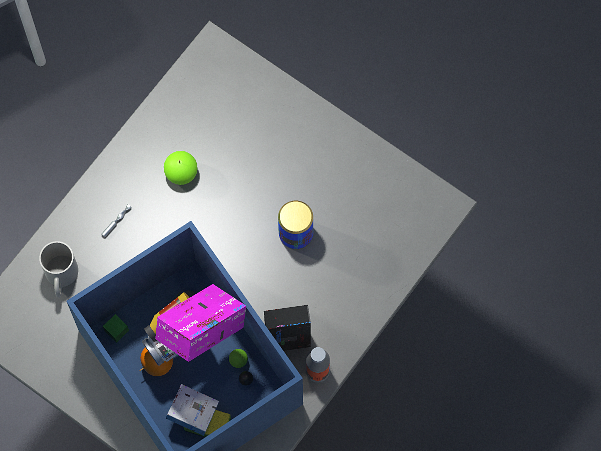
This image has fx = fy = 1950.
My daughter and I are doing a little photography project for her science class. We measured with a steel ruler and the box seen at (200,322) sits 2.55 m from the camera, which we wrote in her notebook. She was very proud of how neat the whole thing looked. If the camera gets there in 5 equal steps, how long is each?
0.51 m

